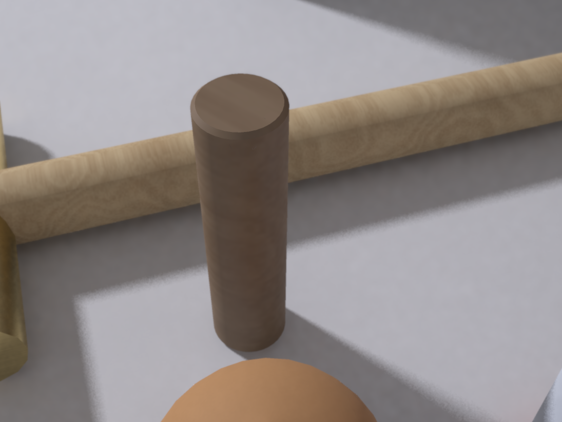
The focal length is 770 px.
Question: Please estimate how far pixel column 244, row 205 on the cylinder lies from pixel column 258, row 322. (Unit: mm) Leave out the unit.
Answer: 51

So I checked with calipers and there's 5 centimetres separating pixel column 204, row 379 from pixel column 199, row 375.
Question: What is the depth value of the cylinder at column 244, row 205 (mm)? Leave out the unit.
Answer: 170

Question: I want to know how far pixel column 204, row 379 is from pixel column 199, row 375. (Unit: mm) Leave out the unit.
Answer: 50

